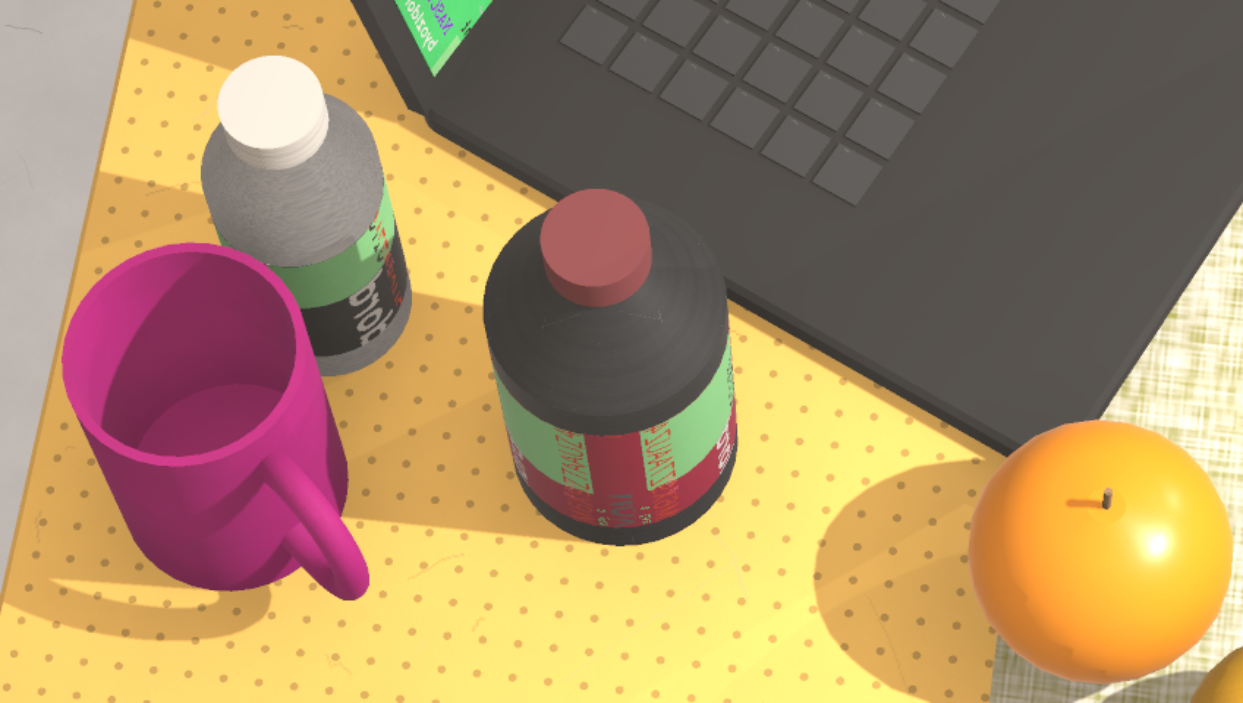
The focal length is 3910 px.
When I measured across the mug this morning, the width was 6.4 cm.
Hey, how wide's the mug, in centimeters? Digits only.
6.4
